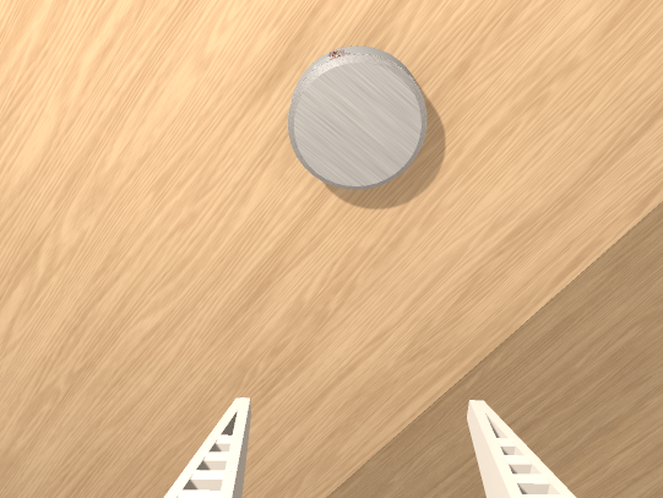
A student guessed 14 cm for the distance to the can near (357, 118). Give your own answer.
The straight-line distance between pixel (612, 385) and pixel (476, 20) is 147.7 cm.
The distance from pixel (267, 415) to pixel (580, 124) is 33.3 cm.
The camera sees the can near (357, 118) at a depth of 37.2 cm.
